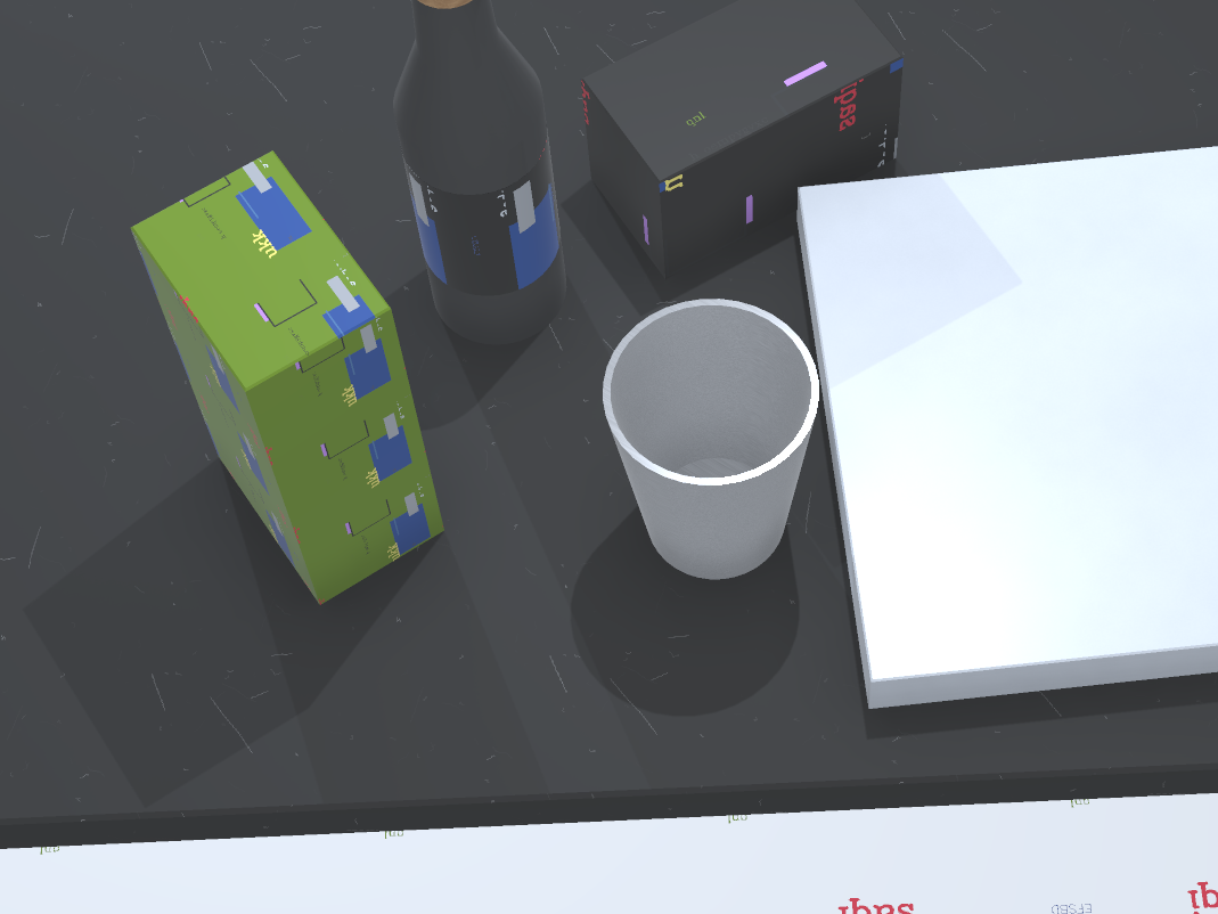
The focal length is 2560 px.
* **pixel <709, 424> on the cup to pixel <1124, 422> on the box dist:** 0.174 meters.
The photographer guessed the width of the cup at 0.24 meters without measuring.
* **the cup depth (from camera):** 1.077 meters.
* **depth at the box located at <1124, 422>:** 1.075 meters.
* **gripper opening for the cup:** 0.079 meters.
